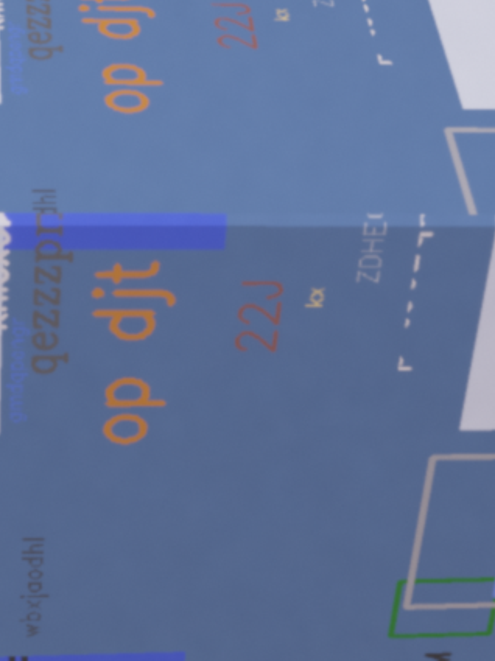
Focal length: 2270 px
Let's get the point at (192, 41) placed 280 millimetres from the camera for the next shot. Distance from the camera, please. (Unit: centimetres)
22.9cm

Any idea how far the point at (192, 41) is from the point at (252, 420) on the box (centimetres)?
3.9cm

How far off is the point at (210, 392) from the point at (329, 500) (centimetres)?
2cm

